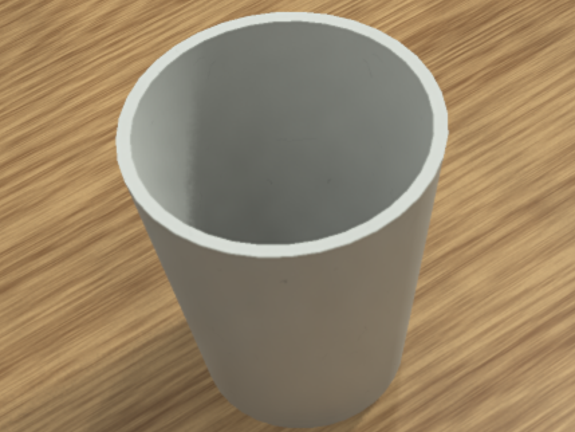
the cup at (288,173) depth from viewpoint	0.39 m
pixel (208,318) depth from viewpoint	0.35 m
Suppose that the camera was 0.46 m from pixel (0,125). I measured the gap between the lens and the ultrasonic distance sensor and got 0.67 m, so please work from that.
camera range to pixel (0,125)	0.46 m
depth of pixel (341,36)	0.36 m
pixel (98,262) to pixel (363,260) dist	0.12 m
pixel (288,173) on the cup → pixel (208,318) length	0.06 m
